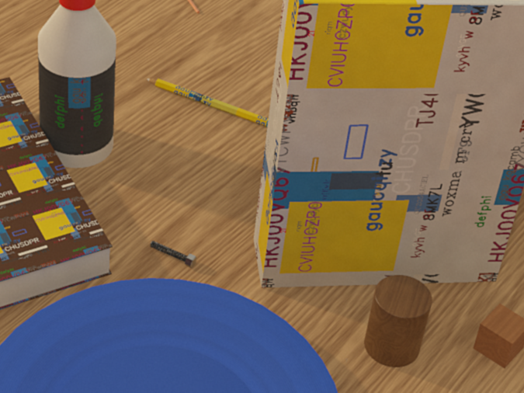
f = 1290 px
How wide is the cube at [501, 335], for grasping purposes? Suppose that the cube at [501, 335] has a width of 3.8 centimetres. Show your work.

True span ~ 3.8 cm (given)
No estimate is needed, so the answer is 3.8 cm.
